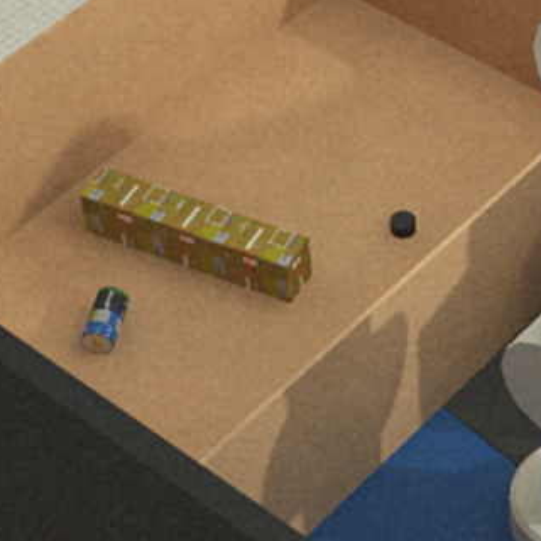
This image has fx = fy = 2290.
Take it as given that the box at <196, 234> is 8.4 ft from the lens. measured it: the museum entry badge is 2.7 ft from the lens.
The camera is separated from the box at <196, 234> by 8.4 ft.
